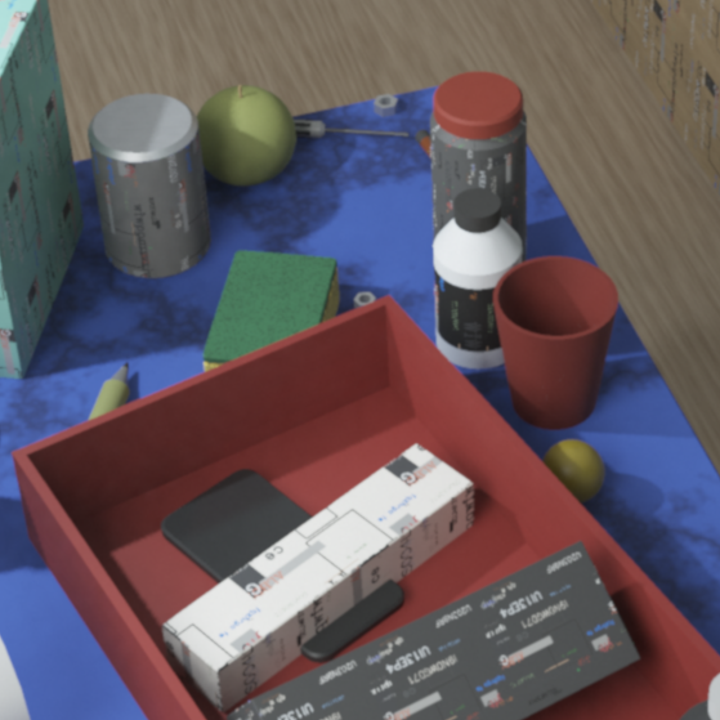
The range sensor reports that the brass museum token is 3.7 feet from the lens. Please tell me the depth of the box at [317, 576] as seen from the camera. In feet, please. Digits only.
4.4
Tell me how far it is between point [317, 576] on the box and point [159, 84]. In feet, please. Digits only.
5.9
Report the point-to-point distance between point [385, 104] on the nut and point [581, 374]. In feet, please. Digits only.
1.2
